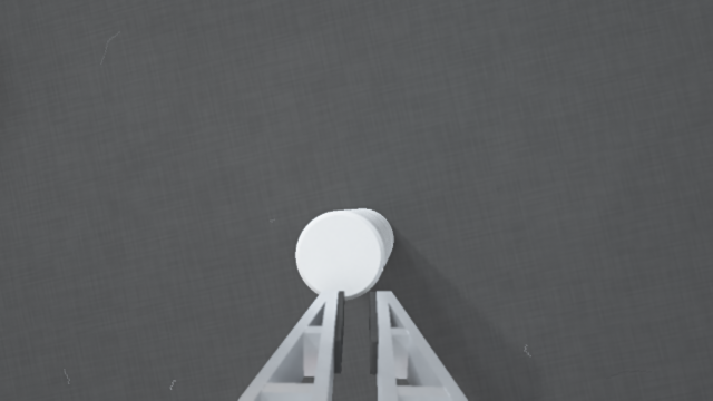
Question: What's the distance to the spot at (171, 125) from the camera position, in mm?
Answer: ~226 millimeters

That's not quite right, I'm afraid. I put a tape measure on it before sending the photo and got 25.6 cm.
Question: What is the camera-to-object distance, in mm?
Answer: 256 millimeters

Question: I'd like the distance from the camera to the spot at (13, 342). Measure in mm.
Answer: ~263 millimeters

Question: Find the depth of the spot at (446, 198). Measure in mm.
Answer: ~243 millimeters

